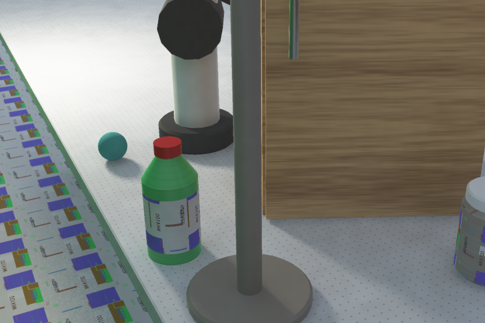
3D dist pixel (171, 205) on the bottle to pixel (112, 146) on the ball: 28 cm
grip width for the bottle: 6 cm
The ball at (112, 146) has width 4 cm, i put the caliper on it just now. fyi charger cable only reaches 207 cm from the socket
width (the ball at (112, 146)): 4 cm
